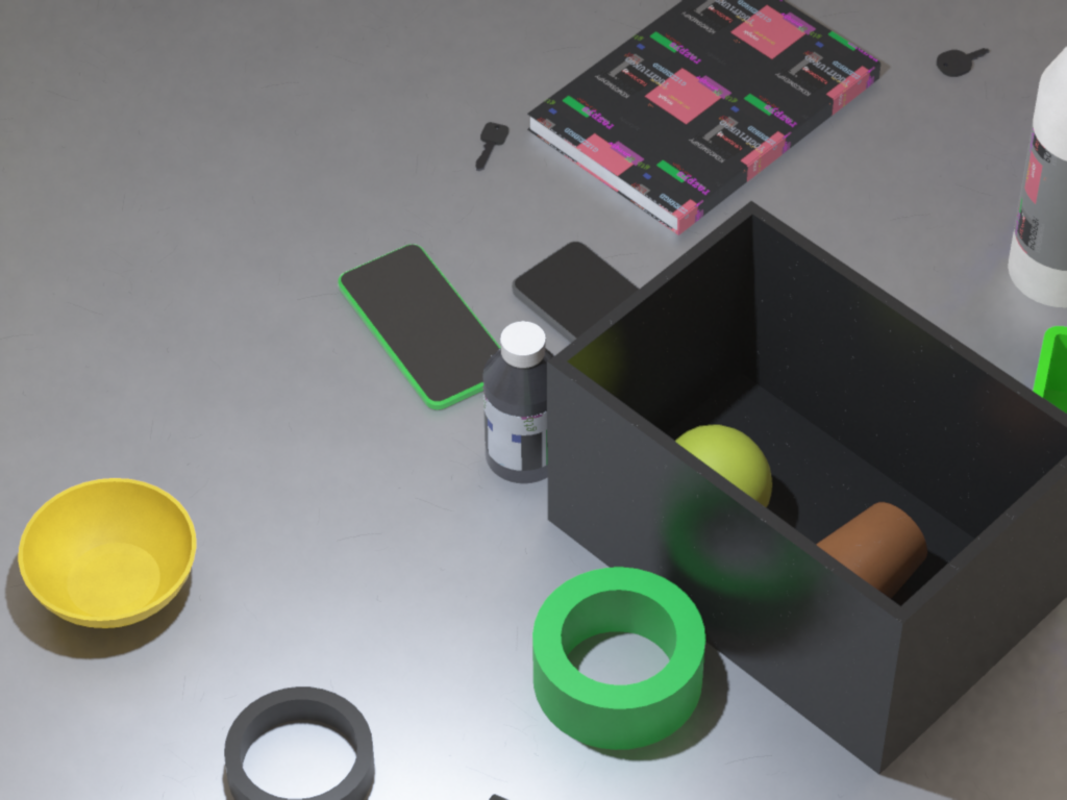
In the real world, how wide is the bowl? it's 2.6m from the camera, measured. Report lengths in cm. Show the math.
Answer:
Depth = 260.0 cm, as given
Endpoints: (19, 553), (195, 553)
Span in the image = 195 - 19 = 176 px
Focal length ≈ 3030 px
Physical span = depth · span in the image / focal length = 260.0 · 176 / 3030 = 15.1 cm
